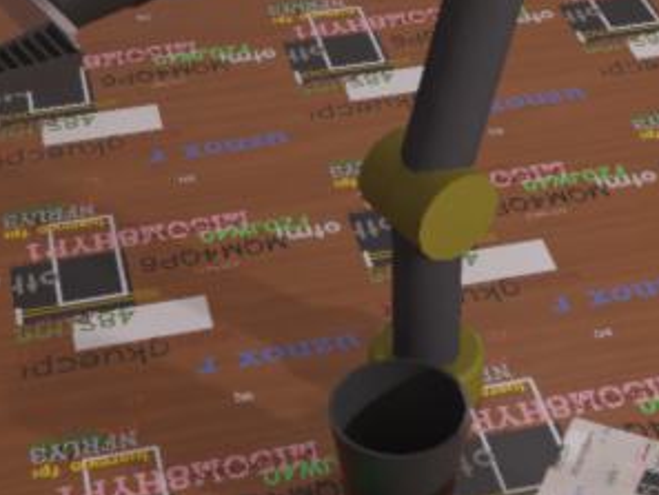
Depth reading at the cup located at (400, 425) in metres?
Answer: 0.975 m
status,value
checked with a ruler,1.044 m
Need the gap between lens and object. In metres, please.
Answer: 1.044 m
